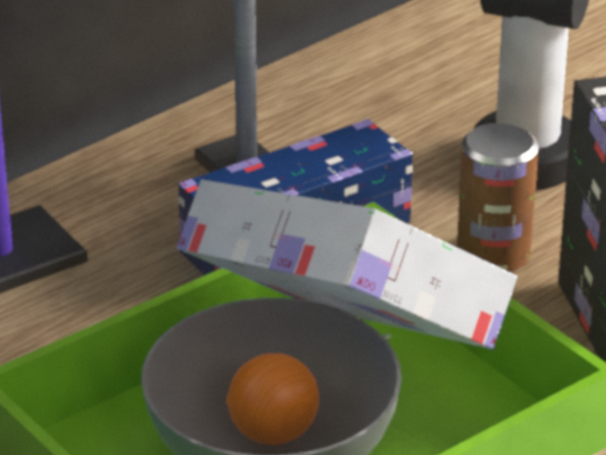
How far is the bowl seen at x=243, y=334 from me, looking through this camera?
The distance from the camera to the bowl seen at x=243, y=334 is 1.8 m.
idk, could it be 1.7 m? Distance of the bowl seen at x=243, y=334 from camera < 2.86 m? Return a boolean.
true
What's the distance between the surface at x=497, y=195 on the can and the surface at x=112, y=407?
The direct distance between the surface at x=497, y=195 on the can and the surface at x=112, y=407 works out to 0.38 m.
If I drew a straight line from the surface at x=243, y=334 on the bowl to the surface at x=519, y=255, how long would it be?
As the crow flies, the surface at x=243, y=334 on the bowl to the surface at x=519, y=255 is 0.29 m.
